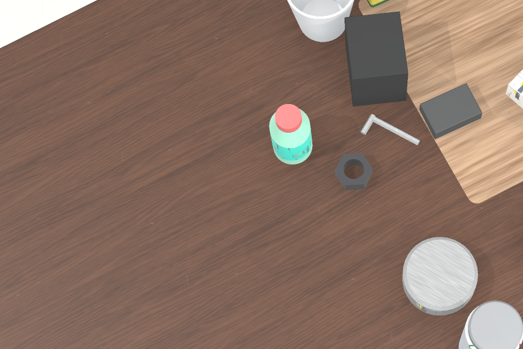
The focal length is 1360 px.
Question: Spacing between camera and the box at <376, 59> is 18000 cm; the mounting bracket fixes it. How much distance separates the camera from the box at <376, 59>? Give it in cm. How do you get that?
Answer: 18000 cm can't be right, so I'll go by the picture.
Real size: about 6.6 cm
Edge pixels: (347, 62), (405, 55)
Apparent size = sqrt((405 - 347)^2 + (62 - 55)^2) = 58 px
Depth = focal length * real size / apparent size = 1360 * 6.6 / 58 = 154.8 cm
